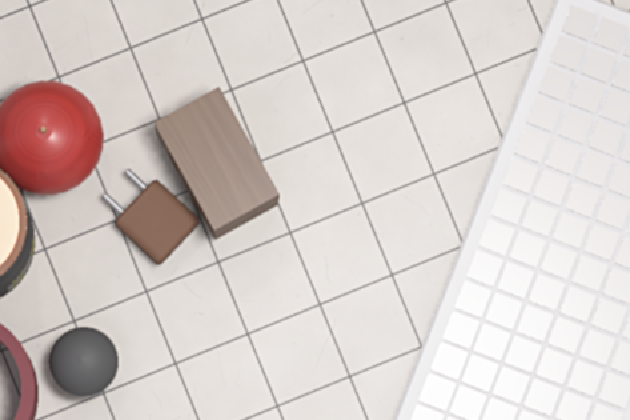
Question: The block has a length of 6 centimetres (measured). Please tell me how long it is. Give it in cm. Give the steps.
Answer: Physical size ≈ 6.0 cm (from the question)
There's nothing to calculate: the length is 6.0 cm.
